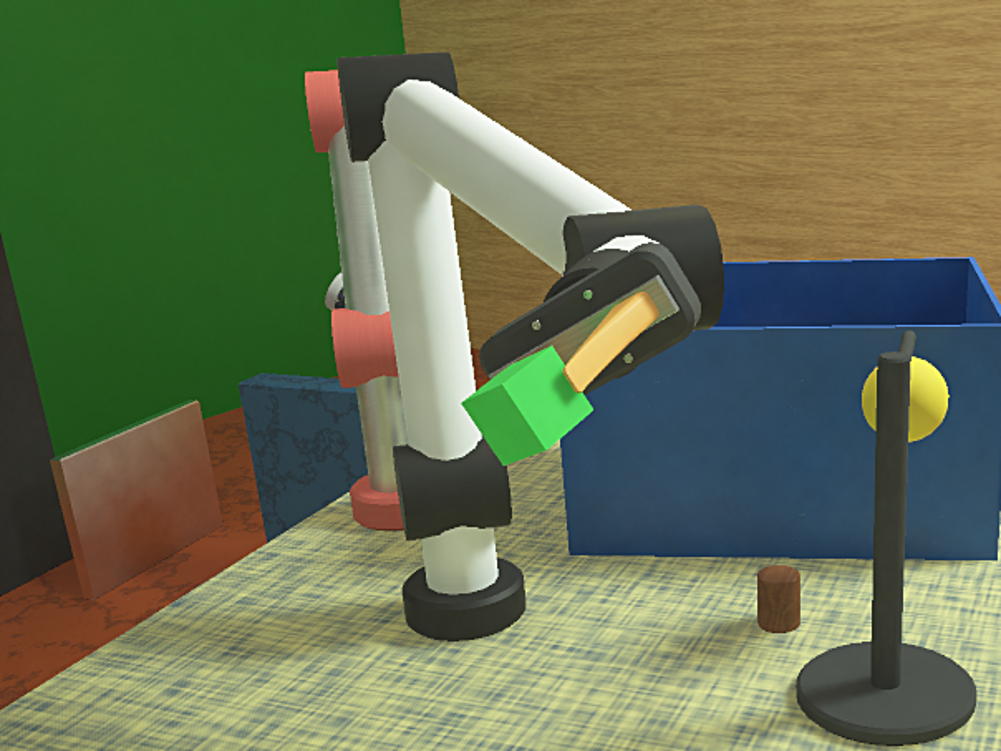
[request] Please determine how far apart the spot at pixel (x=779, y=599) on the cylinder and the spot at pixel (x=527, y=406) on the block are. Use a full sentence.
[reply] Going straight from the spot at pixel (x=779, y=599) on the cylinder to the spot at pixel (x=527, y=406) on the block covers 50.1 cm.
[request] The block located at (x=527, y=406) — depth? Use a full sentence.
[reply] The z-distance from the camera to the block located at (x=527, y=406) is 53.5 cm.
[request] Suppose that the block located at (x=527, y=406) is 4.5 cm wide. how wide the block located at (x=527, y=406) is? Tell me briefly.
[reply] Measured across, the block located at (x=527, y=406) comes to 4.5 cm.
